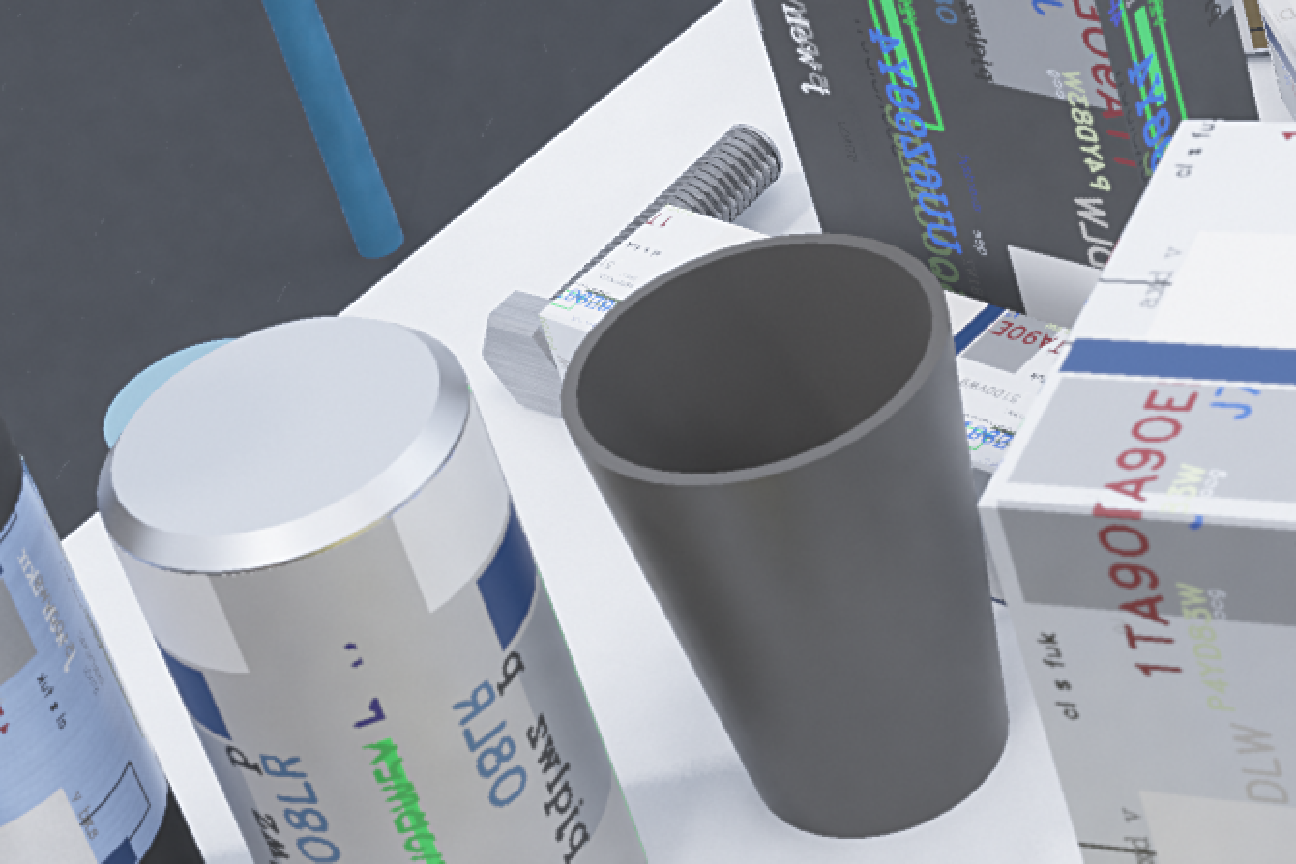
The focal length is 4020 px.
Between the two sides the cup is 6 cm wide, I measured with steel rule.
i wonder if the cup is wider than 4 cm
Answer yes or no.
Yes.

